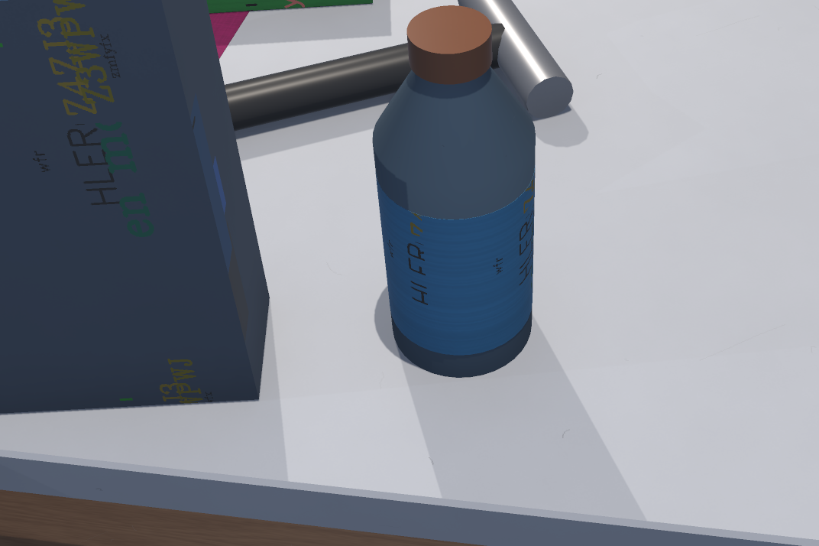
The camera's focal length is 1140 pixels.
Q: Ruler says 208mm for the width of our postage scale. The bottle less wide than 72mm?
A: yes
